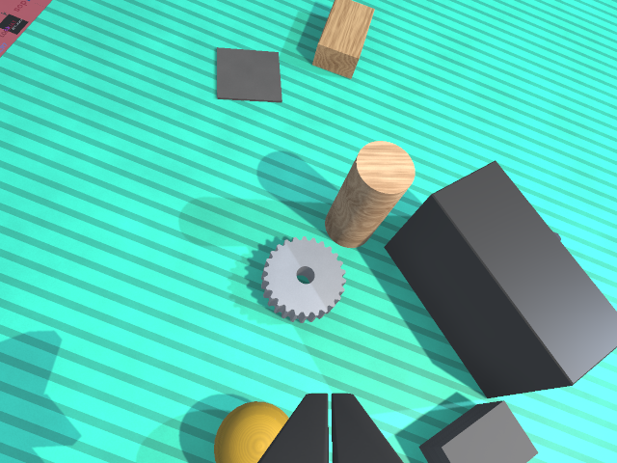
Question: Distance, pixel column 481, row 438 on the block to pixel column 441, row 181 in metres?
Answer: 0.2

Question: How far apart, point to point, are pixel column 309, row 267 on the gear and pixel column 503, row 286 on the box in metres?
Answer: 0.12

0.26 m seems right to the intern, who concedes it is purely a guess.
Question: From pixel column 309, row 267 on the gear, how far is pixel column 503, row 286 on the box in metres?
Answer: 0.12

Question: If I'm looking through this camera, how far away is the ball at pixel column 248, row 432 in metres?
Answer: 0.25

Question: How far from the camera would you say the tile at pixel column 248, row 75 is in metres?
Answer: 0.4

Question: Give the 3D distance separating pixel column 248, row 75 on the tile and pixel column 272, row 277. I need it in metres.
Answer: 0.19

